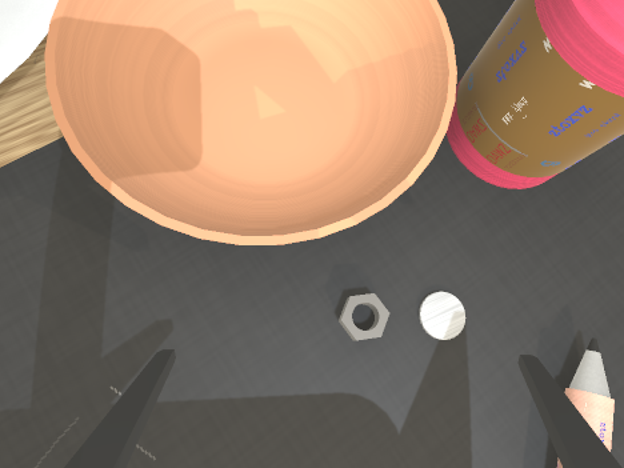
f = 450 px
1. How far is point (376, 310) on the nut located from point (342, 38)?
119 millimetres
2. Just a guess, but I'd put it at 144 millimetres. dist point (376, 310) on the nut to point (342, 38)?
119 millimetres
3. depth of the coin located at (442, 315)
177 millimetres
